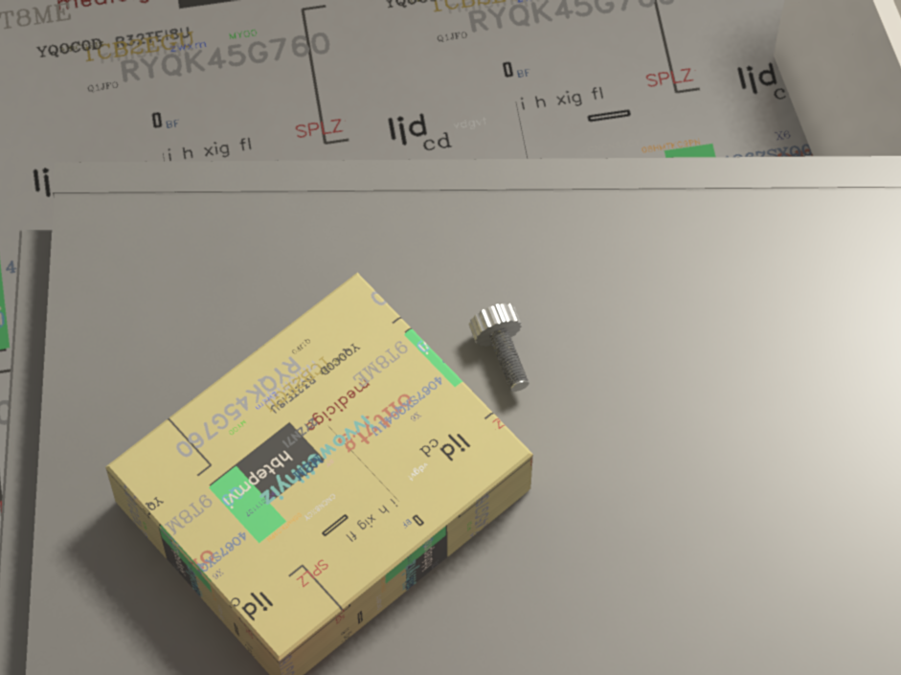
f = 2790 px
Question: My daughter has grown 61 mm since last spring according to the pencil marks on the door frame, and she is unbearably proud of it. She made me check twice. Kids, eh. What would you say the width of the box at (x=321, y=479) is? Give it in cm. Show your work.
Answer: Distance ≈ 77.3 cm
Edge pixels: (188, 583), (450, 369)
Size in pixels = √((450 − 188)² + (583 − 369)²) = 338 px
Actual size = distance × size in pixels ÷ focal length = 77.3 × 338 ÷ 2790 = 9.4 cm
